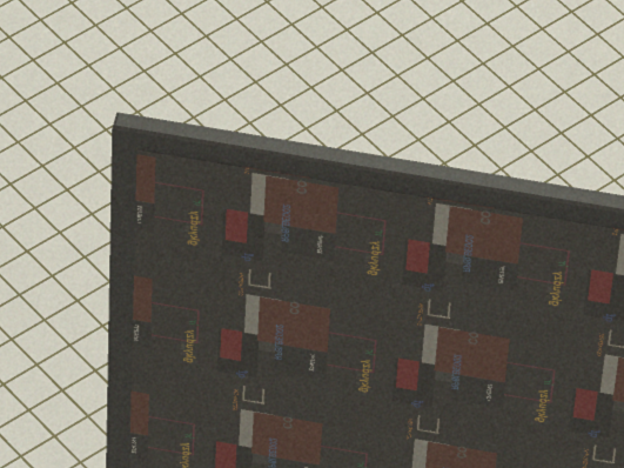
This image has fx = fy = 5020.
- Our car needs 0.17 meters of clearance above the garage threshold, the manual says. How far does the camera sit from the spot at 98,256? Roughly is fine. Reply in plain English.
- 2.2 meters.
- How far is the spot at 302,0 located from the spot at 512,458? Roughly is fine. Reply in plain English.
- Roughly 0.6 meters.
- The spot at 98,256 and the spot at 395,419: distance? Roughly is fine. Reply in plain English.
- About 0.5 meters, straight-line.
